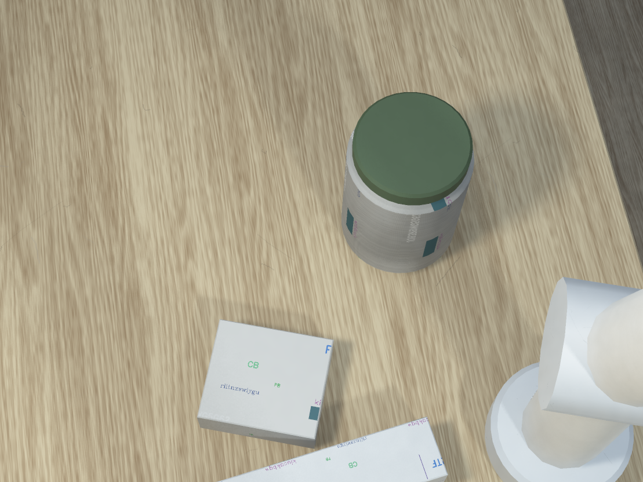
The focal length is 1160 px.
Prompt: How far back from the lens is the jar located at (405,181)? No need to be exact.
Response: Approximately 29 inches

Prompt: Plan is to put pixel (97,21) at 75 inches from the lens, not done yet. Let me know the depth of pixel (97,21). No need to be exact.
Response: Approximately 37 inches

